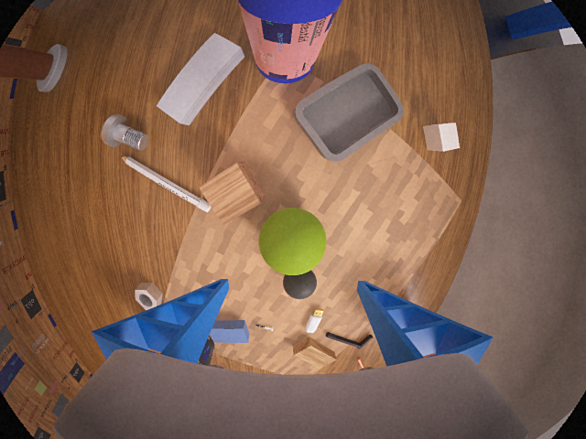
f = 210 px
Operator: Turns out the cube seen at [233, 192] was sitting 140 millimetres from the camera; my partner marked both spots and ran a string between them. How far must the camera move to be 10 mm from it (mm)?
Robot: 130 mm
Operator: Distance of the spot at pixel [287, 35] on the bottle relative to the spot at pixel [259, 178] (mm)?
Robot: about 114 mm
